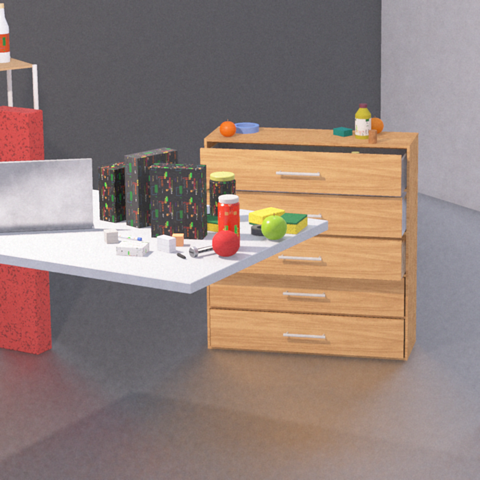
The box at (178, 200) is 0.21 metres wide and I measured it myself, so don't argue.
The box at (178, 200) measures 0.21 metres across.
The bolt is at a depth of 6.75 metres.
